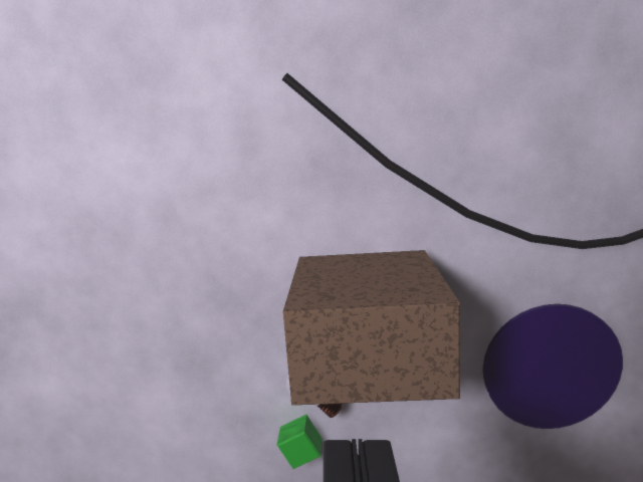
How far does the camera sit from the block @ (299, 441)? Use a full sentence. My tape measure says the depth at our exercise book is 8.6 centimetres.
The range from the camera to the block @ (299, 441) is 33.2 centimetres.
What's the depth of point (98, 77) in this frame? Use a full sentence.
The range from the camera to point (98, 77) is 30.1 centimetres.
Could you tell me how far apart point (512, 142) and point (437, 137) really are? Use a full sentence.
The direct distance between point (512, 142) and point (437, 137) works out to 4.7 centimetres.
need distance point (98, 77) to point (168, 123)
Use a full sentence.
Going straight from point (98, 77) to point (168, 123) covers 5 centimetres.
